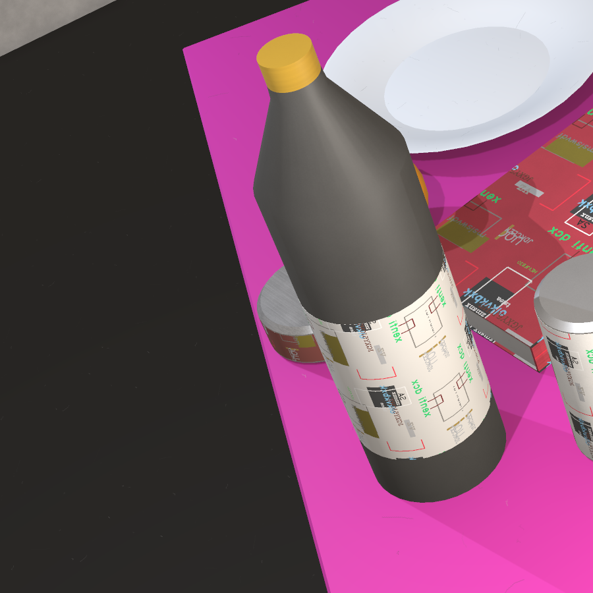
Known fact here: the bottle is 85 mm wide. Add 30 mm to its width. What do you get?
115 mm
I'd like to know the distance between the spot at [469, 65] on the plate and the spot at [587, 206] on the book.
roughly 249 mm
